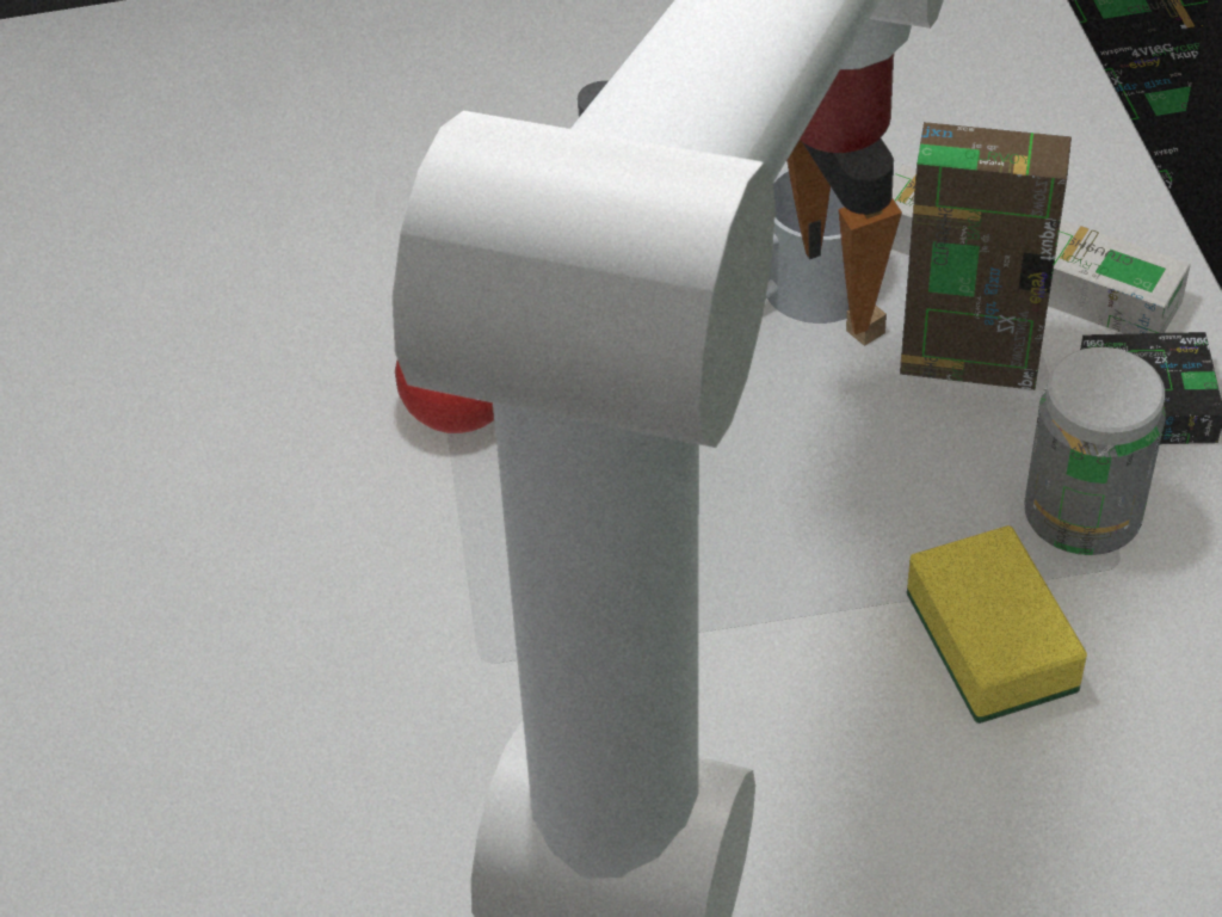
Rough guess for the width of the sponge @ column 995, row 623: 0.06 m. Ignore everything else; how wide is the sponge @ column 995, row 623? 0.07 m
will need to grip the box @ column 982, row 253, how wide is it 0.09 m
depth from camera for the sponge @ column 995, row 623 1.24 m
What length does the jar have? 0.13 m
